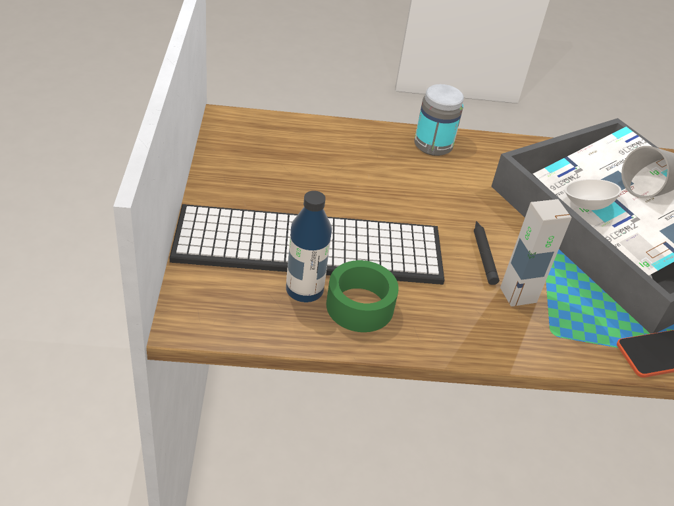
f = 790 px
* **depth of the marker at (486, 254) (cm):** 129.5
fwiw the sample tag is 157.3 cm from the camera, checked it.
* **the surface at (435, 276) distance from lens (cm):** 125
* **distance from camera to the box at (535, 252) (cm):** 115.9
